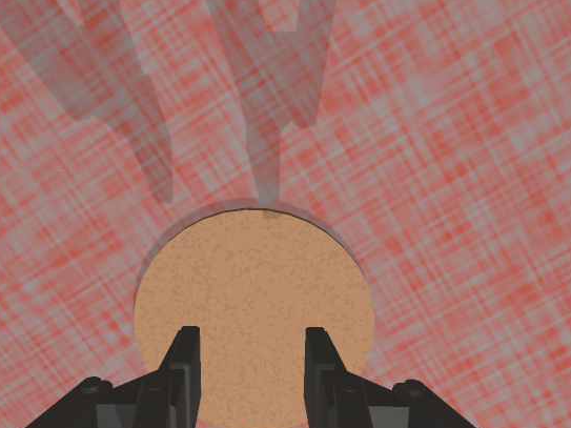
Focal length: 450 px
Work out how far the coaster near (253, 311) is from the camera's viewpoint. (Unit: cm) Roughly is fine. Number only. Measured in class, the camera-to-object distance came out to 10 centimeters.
10
